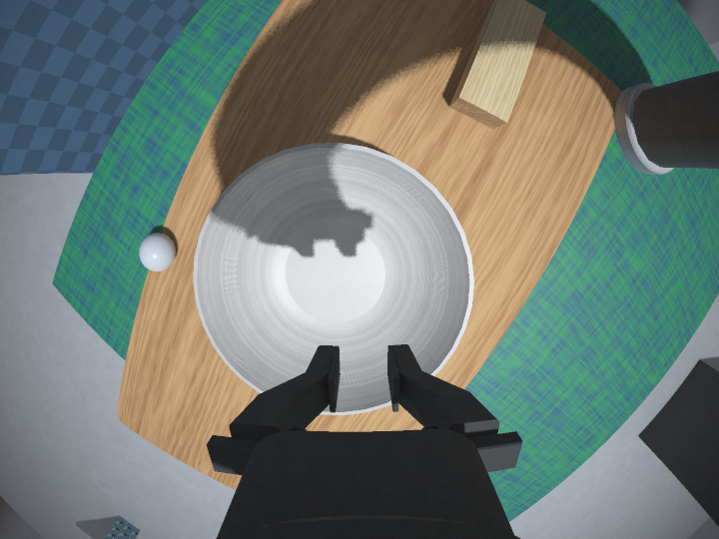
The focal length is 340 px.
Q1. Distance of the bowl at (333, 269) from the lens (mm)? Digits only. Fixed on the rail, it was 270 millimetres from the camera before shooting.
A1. 270

